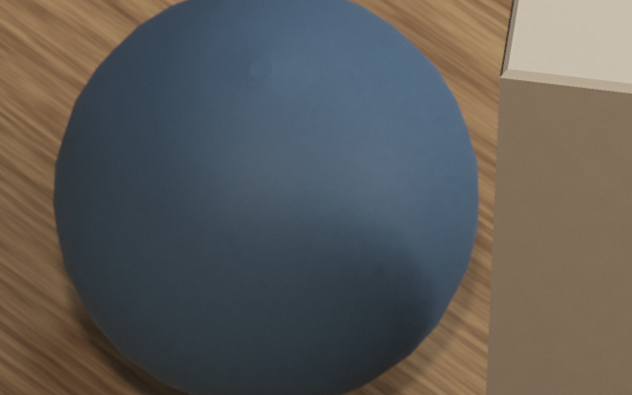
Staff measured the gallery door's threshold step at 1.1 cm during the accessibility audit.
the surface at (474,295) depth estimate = 62 cm
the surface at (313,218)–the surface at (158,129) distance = 3 cm
